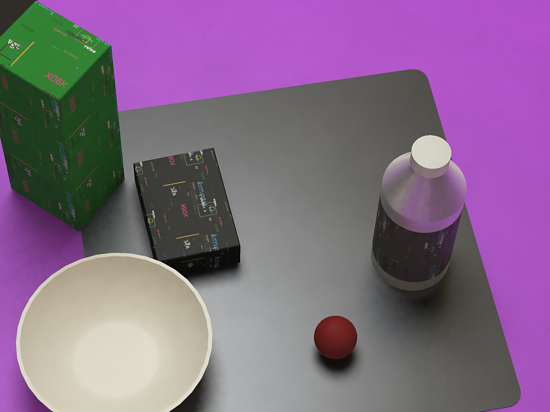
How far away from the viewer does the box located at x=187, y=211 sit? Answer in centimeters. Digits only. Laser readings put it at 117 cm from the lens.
117

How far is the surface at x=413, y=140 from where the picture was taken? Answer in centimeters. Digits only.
124

